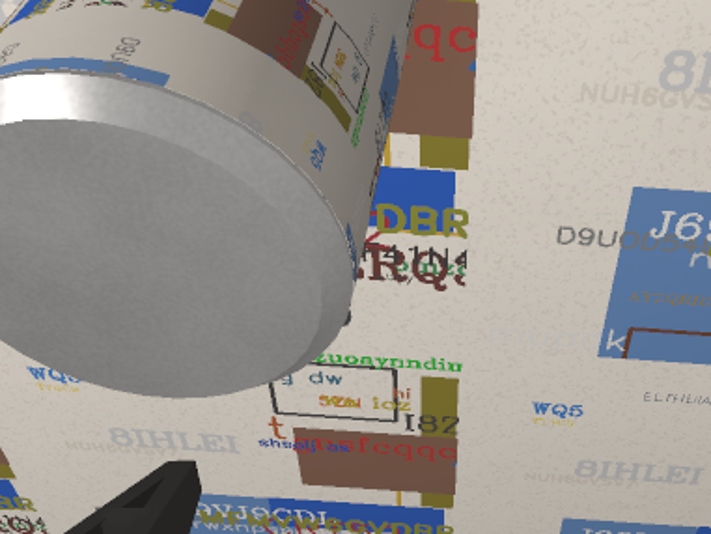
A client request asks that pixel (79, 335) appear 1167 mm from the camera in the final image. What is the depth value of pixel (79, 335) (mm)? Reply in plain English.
The z-distance from the camera to pixel (79, 335) is 152 mm.

